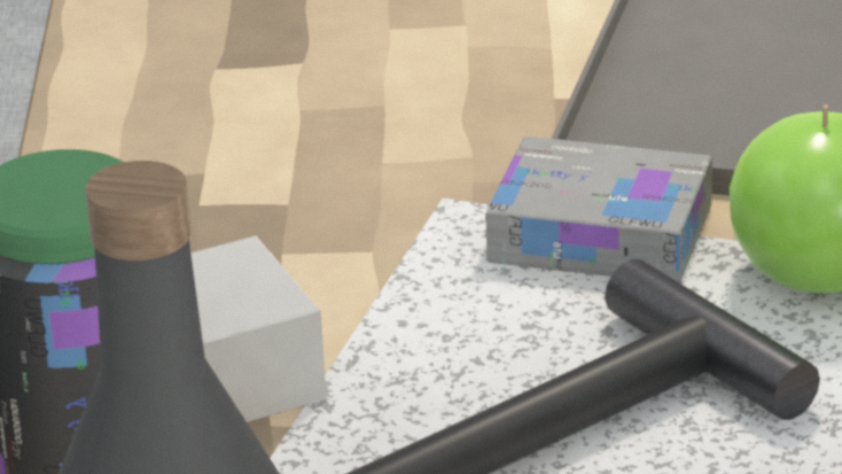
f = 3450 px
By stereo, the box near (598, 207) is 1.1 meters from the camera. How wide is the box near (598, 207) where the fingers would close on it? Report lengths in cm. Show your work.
Depth ≈ 110.0 cm (given)
Endpoints: (494, 198), (705, 220)
Size in the image = √((705 − 494)² + (220 − 198)²) = 212 px
True size = depth × size in the image / focal length = 110.0 × 212 / 3450 = 6.8 cm
